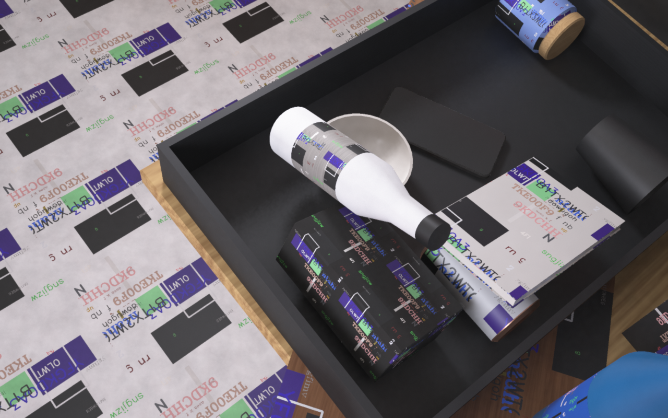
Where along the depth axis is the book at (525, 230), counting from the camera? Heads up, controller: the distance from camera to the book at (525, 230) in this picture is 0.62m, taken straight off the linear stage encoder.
0.62m.
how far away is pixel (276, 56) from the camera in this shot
About 1.774m.
